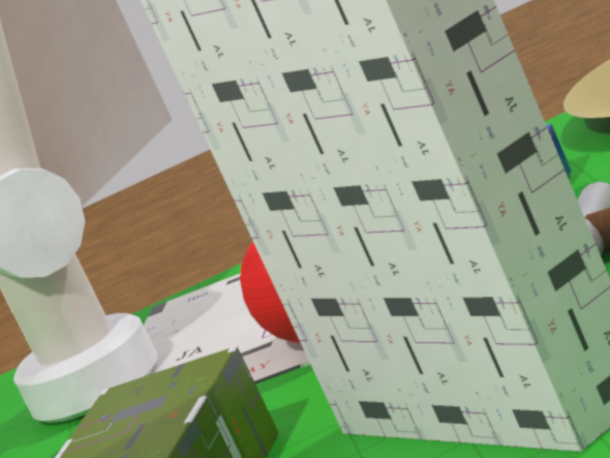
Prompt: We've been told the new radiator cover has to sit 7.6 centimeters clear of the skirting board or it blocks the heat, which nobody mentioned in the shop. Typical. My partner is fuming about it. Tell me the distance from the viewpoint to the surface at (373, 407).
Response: 116.7 centimeters.

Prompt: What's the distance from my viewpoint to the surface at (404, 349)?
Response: 111.7 centimeters.

